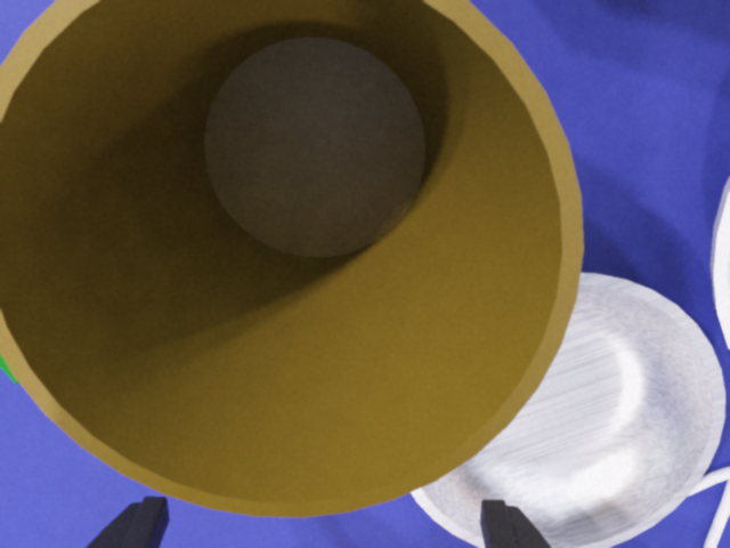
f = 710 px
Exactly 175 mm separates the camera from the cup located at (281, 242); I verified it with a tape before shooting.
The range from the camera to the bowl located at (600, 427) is 193 mm.
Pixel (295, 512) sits 109 mm from the camera.
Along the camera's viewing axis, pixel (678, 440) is 183 mm out.
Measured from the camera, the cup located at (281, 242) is 175 mm away.
